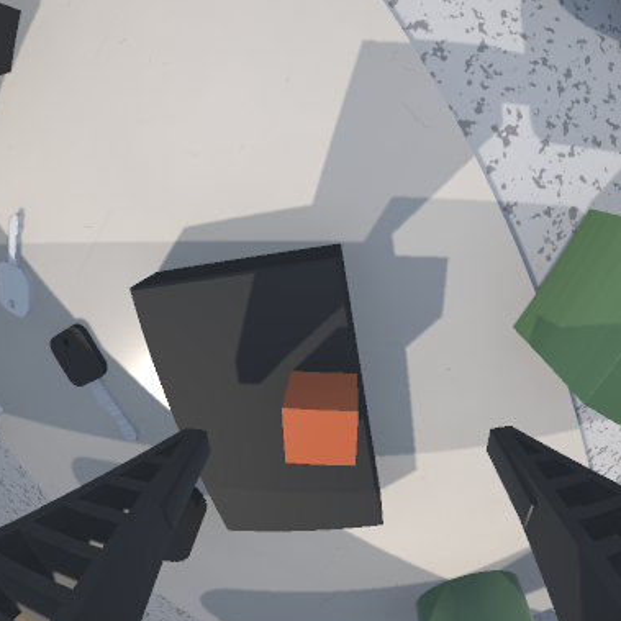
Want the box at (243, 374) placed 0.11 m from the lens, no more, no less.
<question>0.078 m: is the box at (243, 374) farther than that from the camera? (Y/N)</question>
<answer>Y</answer>
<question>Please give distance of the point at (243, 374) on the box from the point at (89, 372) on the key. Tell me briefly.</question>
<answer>Looks like 0.077 m.</answer>
